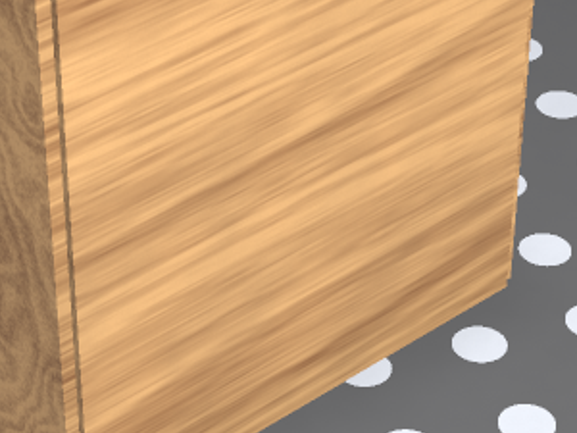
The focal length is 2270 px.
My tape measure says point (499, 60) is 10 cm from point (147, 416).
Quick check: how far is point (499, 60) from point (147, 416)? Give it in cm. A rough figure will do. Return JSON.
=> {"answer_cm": 10}
